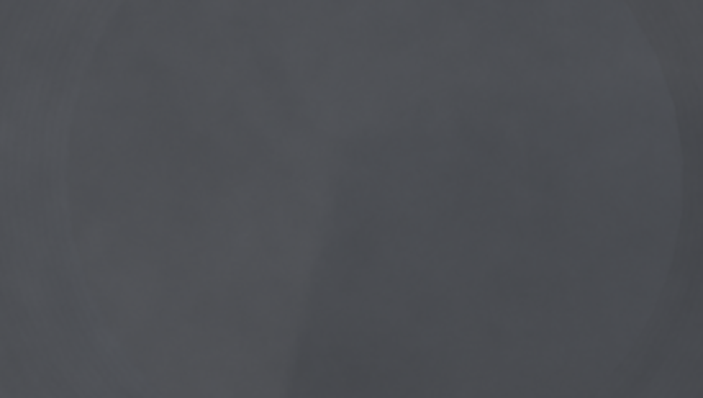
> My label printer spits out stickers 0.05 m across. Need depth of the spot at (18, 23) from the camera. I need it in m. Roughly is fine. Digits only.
0.28
